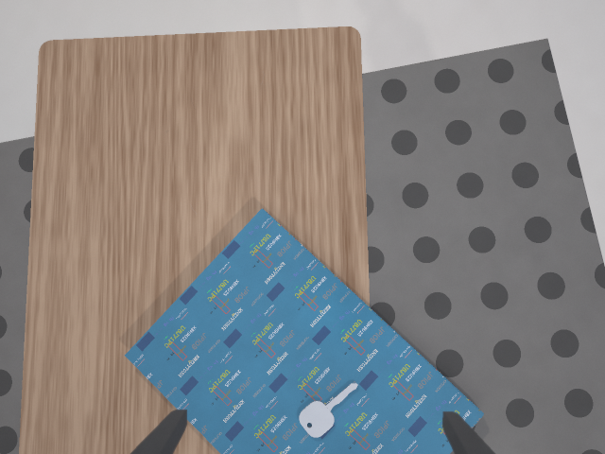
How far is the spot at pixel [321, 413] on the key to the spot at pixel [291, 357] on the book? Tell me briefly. Looks like 5 cm.
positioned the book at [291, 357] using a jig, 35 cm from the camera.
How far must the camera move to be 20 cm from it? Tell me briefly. It works out to 15 cm.
